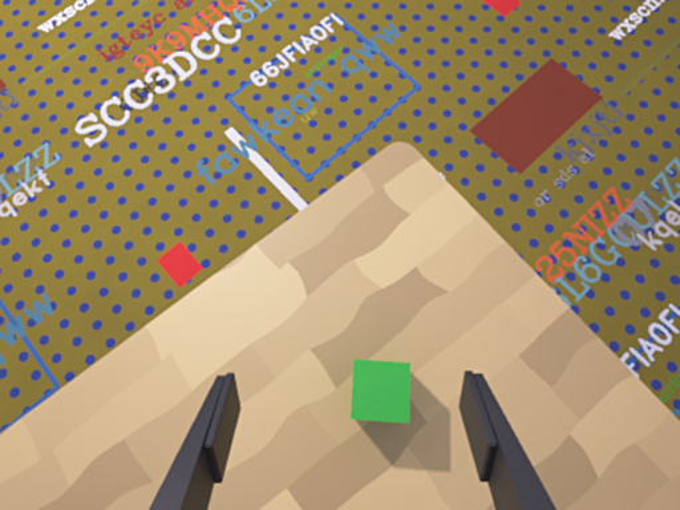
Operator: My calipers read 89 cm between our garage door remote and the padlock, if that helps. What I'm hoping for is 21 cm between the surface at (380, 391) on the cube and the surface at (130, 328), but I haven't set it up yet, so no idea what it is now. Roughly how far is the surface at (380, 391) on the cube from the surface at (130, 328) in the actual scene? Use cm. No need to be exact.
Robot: 17 cm
